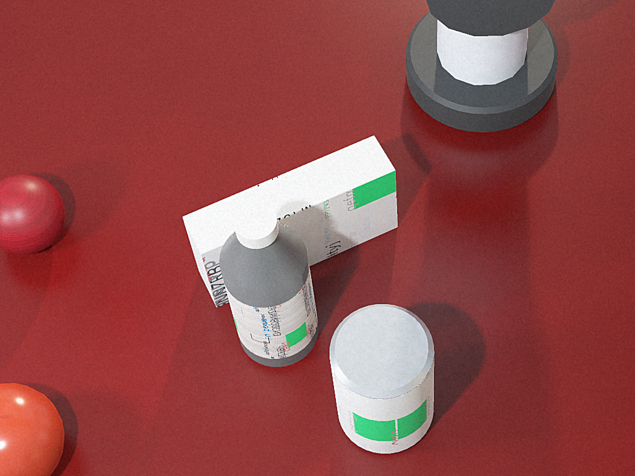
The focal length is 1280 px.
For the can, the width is 7.1 centimeters.
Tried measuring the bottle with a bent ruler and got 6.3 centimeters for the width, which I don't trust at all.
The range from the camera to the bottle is 91.3 centimeters.
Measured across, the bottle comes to 6.2 centimeters.
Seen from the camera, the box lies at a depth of 99.3 centimeters.
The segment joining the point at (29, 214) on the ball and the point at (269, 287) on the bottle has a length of 24 centimeters.
